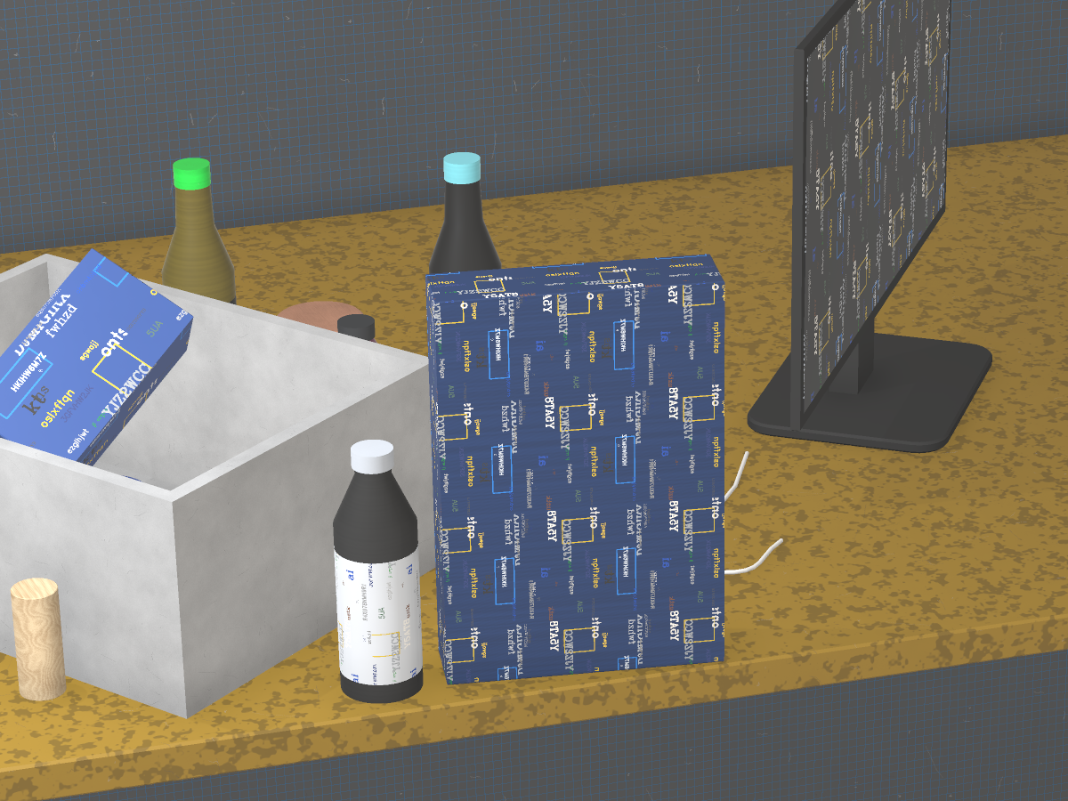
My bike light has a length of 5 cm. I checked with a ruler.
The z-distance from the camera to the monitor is 291 cm.
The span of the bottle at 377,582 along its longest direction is 19 cm.
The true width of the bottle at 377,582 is 6 cm.
